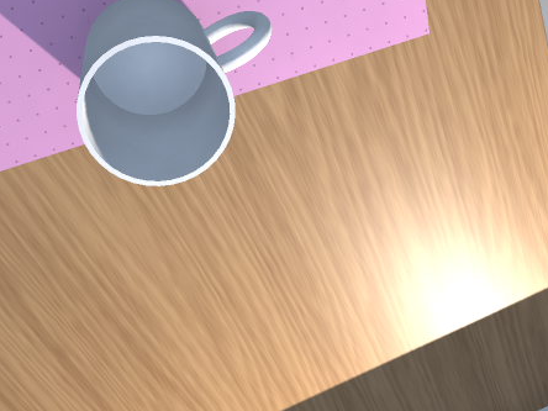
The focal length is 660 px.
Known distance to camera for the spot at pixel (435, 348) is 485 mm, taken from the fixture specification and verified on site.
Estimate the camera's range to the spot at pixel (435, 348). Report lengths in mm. 485 mm
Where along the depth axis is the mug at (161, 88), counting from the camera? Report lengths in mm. approximately 349 mm
